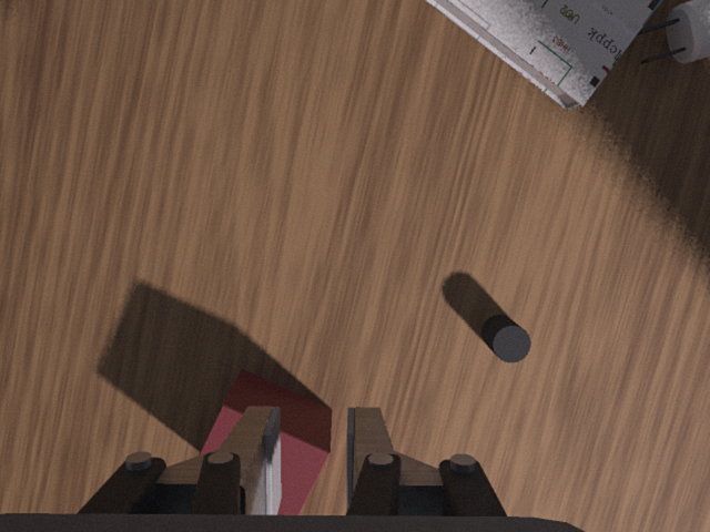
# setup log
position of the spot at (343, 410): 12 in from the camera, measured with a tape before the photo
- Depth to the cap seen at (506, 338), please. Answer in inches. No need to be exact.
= 11
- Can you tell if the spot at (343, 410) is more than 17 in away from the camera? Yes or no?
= no
